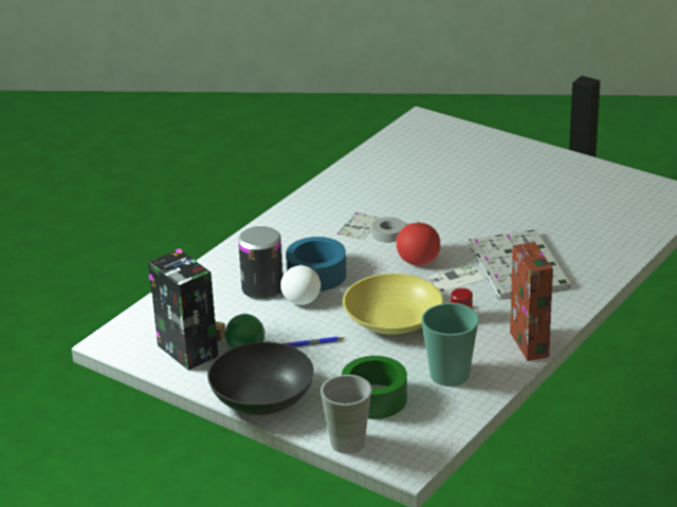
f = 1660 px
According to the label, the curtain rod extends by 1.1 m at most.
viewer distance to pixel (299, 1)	5.5 m
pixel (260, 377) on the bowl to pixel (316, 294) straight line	0.2 m
